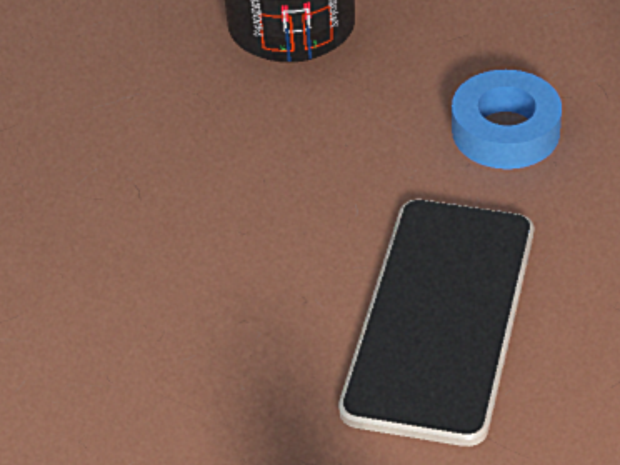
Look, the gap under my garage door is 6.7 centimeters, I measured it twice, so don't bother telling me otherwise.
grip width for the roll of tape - 5.9 centimeters.
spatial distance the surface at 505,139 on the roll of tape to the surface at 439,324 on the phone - 12.5 centimeters.
